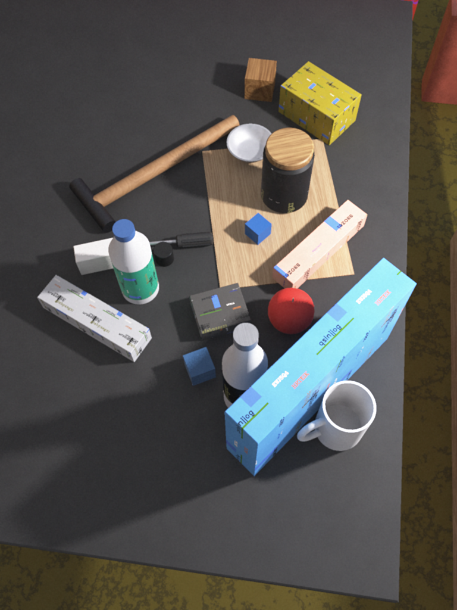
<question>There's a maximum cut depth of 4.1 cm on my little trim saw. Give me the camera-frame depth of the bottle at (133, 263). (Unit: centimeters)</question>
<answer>It's about 93.6 cm away.</answer>
